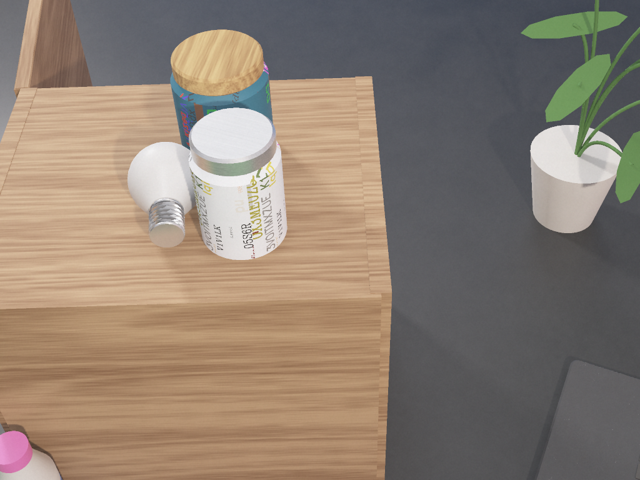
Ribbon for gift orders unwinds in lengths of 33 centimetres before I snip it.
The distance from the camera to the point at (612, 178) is 99 centimetres.
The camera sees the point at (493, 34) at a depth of 135 centimetres.
